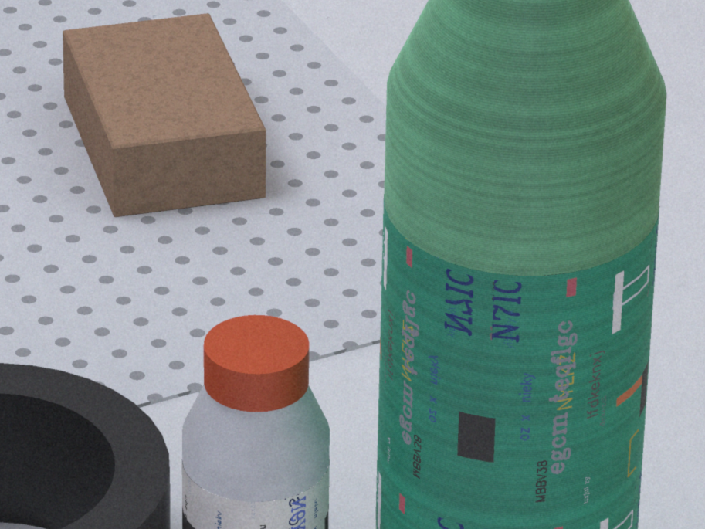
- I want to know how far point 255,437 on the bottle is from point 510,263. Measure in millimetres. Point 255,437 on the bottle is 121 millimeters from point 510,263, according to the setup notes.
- From what you told me, 121 millimeters.
